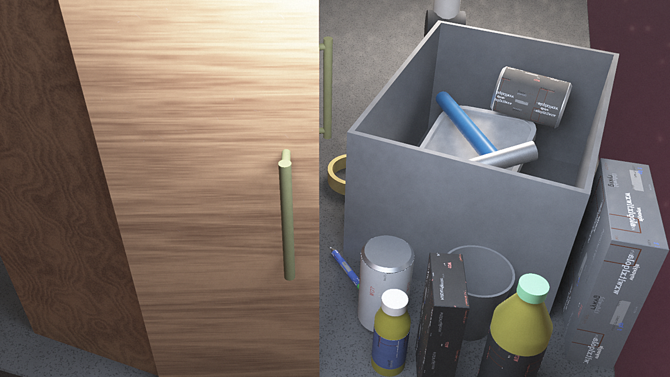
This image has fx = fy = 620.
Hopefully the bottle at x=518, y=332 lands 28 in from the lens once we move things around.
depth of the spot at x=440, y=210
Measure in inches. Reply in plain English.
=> Roughly 31.6 in from the viewpoint.
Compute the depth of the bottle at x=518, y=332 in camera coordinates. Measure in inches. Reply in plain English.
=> Depth: 25.3 in.
